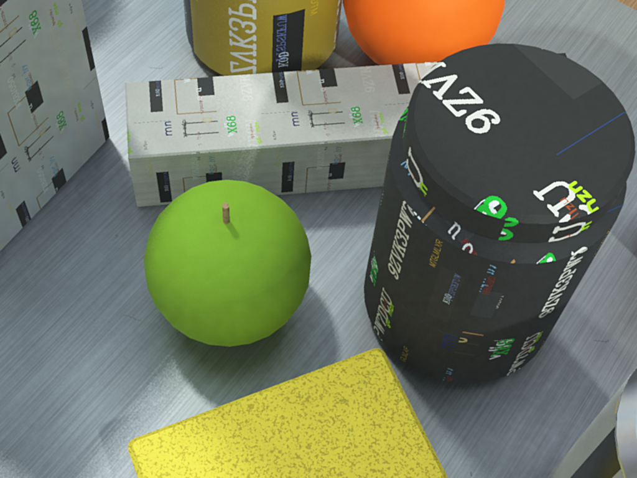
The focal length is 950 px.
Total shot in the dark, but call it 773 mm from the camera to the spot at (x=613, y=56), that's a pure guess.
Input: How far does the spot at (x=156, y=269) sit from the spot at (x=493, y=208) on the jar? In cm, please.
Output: Around 13.3cm.
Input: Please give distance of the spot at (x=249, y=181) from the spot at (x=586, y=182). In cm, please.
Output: Around 16.7cm.
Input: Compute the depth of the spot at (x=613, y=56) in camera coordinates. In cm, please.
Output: Around 48.6cm.
